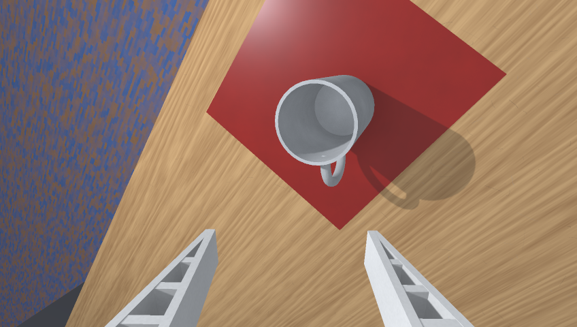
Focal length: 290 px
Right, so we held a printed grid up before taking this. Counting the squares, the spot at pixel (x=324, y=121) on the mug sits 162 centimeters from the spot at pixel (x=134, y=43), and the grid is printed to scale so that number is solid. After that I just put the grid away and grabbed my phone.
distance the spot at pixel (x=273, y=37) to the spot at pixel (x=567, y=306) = 55 centimeters.
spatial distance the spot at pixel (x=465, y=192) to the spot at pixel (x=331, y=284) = 28 centimeters.
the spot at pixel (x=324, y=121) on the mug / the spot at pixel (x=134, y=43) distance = 162 centimeters.
